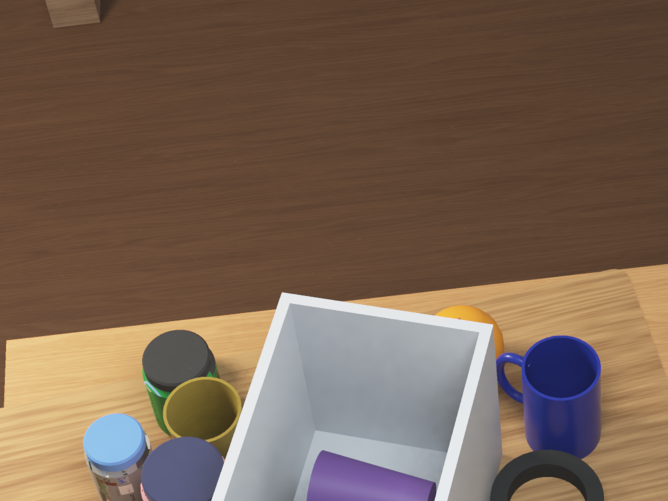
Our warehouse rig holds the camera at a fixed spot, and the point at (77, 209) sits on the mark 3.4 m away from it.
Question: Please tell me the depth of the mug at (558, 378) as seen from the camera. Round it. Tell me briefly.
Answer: Depth: 2.1 m.

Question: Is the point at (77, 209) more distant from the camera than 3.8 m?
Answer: No.

